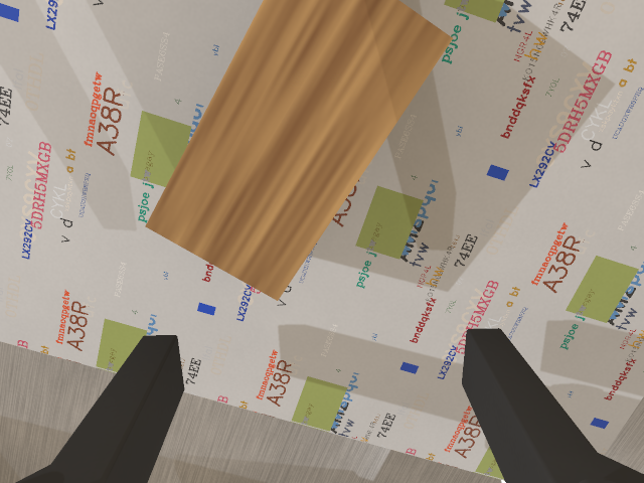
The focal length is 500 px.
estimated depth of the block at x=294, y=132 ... 8.6 centimetres.
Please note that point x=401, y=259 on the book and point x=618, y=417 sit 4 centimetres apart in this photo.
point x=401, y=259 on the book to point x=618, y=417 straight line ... 4 centimetres.
